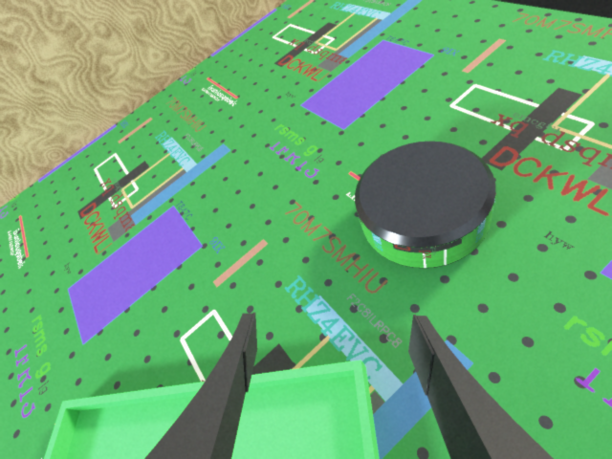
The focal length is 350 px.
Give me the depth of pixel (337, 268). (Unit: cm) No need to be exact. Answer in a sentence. The range from the camera to pixel (337, 268) is 25 cm.
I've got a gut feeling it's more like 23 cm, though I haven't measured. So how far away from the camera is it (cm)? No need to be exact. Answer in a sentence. The distance between the lens and pixel (337, 268) is 25 cm.
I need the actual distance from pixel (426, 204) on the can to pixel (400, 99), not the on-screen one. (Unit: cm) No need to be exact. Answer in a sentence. From pixel (426, 204) on the can to pixel (400, 99) it is 15 cm.
